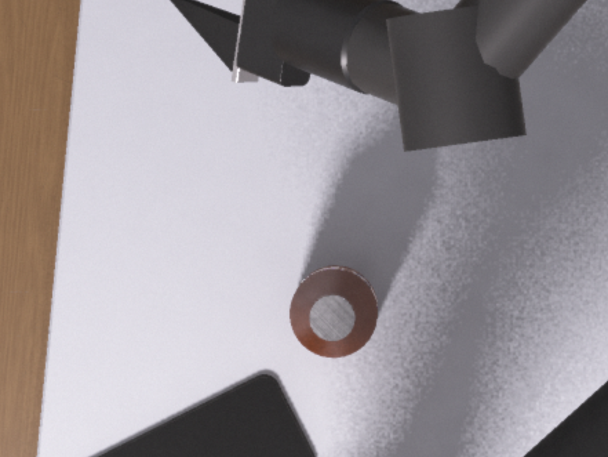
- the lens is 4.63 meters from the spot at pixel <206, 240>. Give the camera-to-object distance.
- From what you told me, 4.63 meters.
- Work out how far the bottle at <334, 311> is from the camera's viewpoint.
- Depth: 4.32 meters.
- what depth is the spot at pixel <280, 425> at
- The camera is 4.62 meters from the spot at pixel <280, 425>.
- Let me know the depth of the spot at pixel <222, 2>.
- The depth is 4.63 meters.
